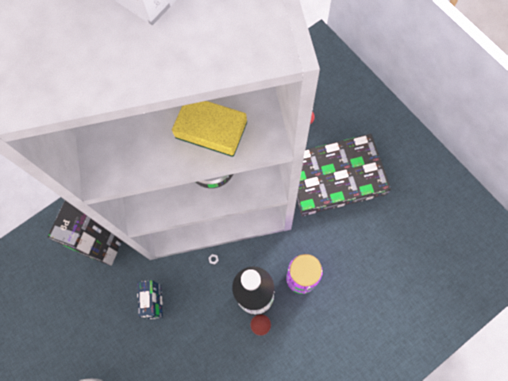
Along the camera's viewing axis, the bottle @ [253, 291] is 31.7 inches out.
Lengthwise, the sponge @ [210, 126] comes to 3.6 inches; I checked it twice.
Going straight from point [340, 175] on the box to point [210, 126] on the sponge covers 19.9 inches.
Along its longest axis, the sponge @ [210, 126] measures 3.6 inches.
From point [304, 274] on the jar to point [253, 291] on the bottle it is 6.5 inches.
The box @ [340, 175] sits 43 inches from the camera.
